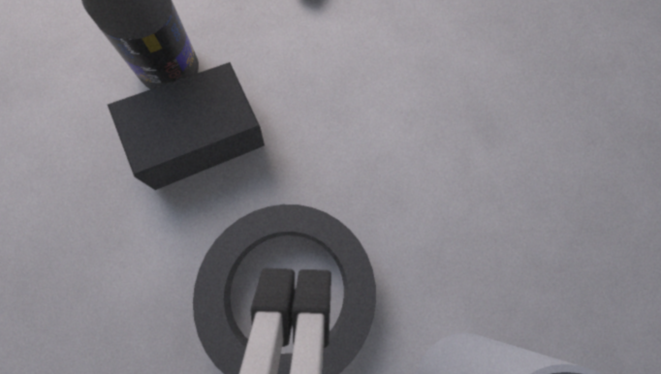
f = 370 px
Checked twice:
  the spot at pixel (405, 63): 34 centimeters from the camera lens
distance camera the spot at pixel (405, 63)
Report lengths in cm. That's 34 centimeters.
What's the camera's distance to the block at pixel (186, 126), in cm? The camera is 26.4 centimeters from the block at pixel (186, 126).
